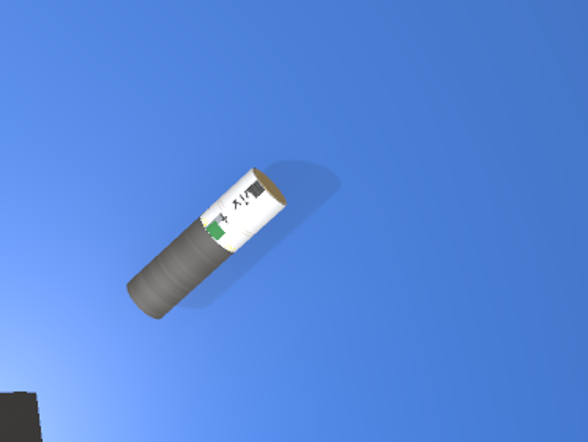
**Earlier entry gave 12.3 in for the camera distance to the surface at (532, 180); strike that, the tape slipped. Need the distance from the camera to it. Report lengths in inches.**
14.5 in.

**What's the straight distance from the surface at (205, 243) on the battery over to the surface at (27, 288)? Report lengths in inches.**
3 in.

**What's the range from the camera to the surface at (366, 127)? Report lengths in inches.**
14.3 in.

